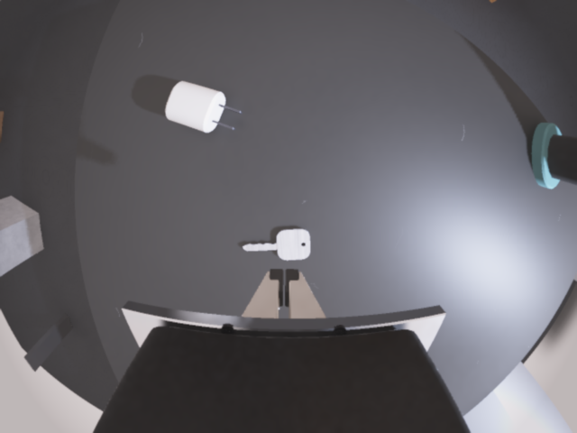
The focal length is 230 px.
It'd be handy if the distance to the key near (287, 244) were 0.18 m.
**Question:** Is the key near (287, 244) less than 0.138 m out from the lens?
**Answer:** No

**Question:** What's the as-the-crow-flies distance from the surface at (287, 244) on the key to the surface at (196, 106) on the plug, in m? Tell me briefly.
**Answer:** About 0.128 m apart.

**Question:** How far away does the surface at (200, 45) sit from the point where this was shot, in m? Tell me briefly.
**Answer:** About 0.142 m.

